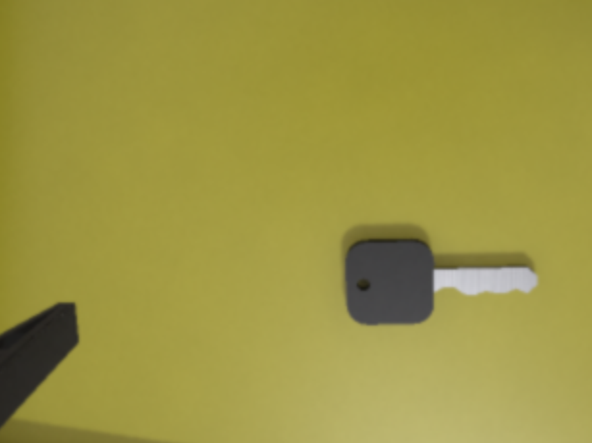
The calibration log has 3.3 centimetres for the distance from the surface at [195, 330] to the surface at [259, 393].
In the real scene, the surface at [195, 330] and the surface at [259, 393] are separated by 3.3 centimetres, point to point.
